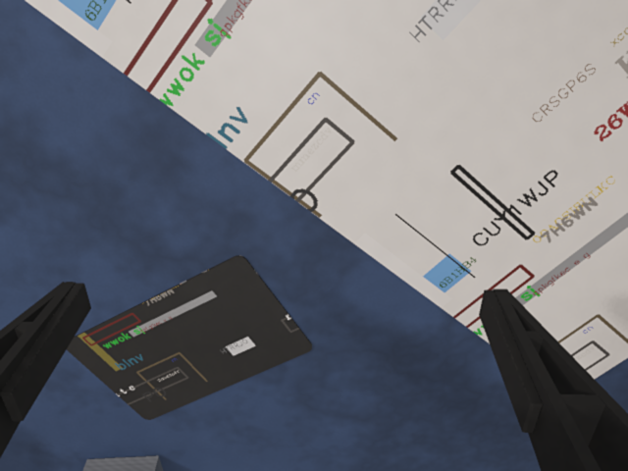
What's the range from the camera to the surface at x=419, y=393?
9.1 inches

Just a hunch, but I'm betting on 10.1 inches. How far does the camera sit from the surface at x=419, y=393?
9.1 inches

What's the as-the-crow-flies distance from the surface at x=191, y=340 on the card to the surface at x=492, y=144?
5.3 inches

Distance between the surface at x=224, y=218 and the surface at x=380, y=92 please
2.6 inches

